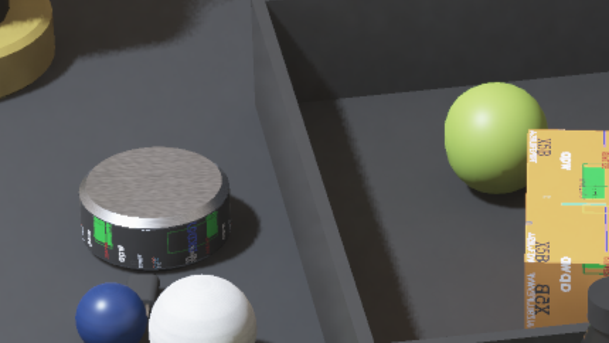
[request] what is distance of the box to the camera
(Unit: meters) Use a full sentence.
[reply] The box sits 1.63 metres from the camera.
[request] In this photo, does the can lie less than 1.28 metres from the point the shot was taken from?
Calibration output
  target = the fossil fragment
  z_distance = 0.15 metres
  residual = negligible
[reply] No
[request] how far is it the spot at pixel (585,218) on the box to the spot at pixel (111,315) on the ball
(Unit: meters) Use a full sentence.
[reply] In the real scene, the spot at pixel (585,218) on the box and the spot at pixel (111,315) on the ball are separated by 0.25 metres, point to point.
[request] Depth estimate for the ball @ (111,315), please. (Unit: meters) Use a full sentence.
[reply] The z-distance from the camera to the ball @ (111,315) is 1.67 metres.
